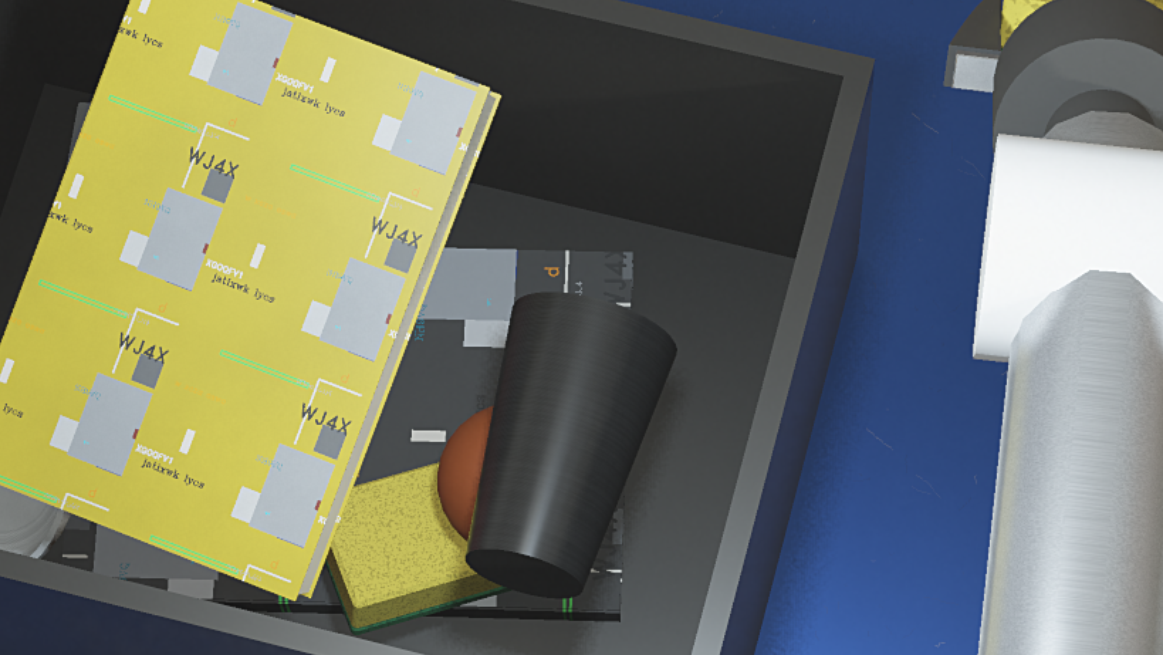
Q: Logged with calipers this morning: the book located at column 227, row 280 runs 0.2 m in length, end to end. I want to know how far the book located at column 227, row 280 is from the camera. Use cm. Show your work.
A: Actual span ~ 20.0 cm, as given
Edges: (130, 535), (323, 26)
Apparent span = sqrt((323 - 130)**2 + (535 - 26)**2) = 544 px
Focal length ~ 4120 px
Depth = focal length * actual span / apparent span = 4120 * 20.0 / 544 = 151.5 cm
